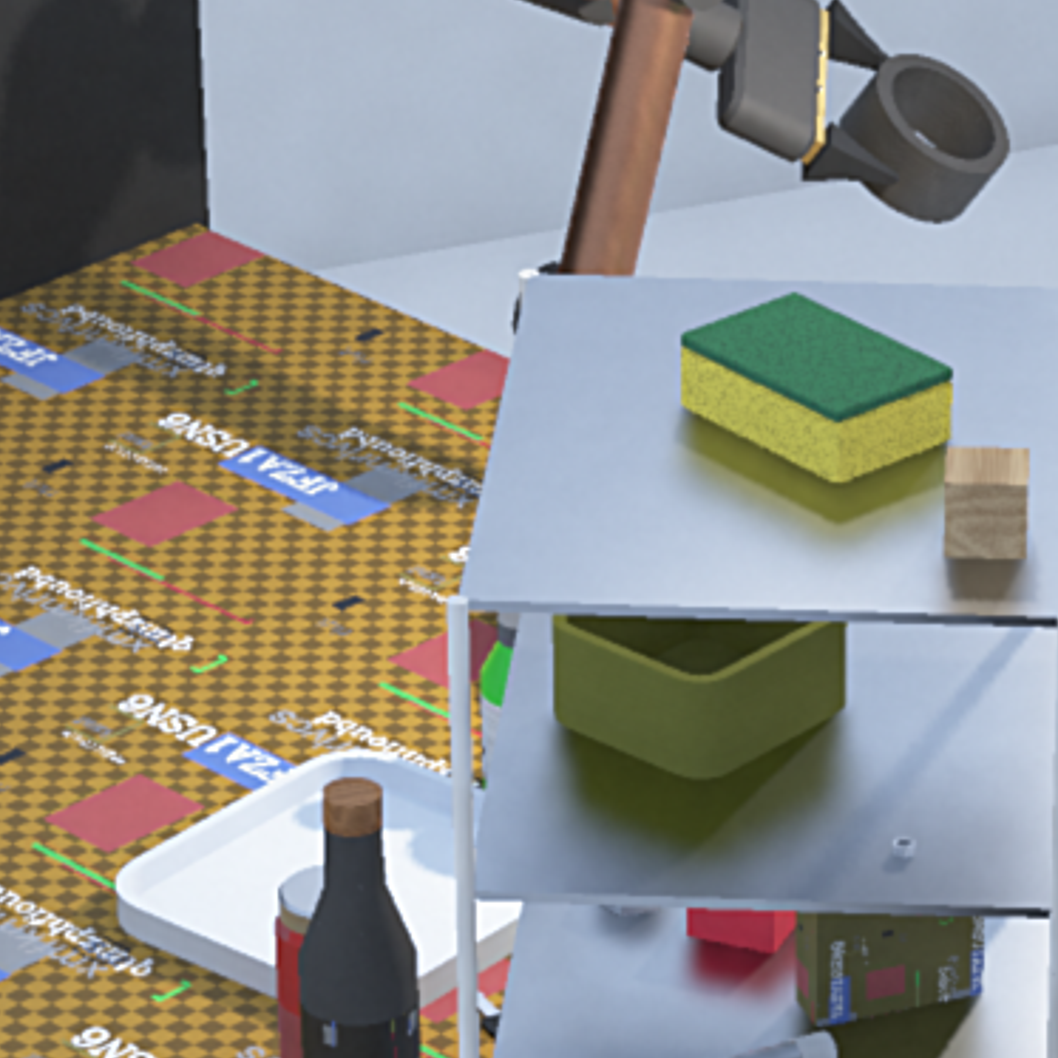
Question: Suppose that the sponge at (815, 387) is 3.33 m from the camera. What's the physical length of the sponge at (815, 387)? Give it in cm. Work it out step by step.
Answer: Distance from the camera ≈ 333.0 cm (as stated)
Endpoints: (694, 329), (934, 445)
Span in pixels = √((934 − 694)² + (445 − 329)²) = 267 px
Focal length ≈ 6580 px
Actual span = distance from the camera × span in pixels / focal length = 333.0 × 267 / 6580 = 13.5 cm
